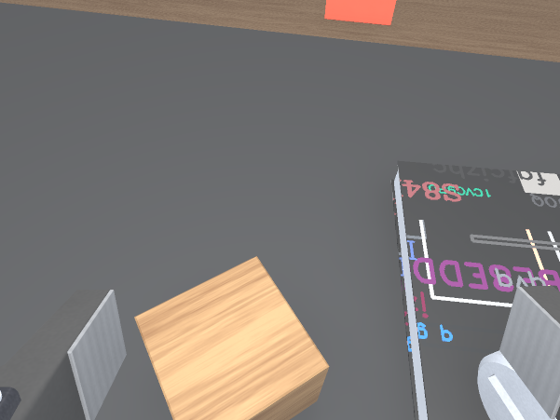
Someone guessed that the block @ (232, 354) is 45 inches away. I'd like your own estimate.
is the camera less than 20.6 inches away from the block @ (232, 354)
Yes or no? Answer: yes
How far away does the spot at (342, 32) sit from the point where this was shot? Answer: ~89.8 inches
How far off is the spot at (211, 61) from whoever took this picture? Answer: ~12.6 inches
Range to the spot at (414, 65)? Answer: ~12.6 inches
